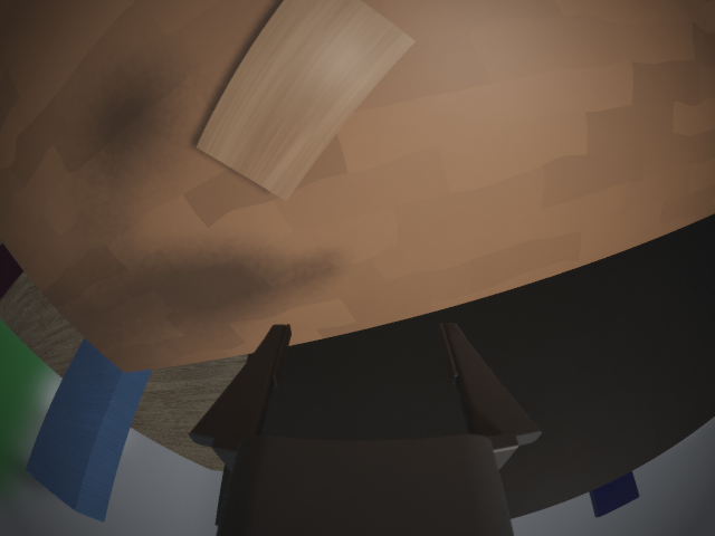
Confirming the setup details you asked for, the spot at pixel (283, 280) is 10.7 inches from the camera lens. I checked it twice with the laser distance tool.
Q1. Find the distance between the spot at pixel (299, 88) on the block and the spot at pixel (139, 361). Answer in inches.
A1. I get 17.7 inches.

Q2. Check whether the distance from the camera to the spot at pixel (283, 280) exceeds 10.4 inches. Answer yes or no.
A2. yes

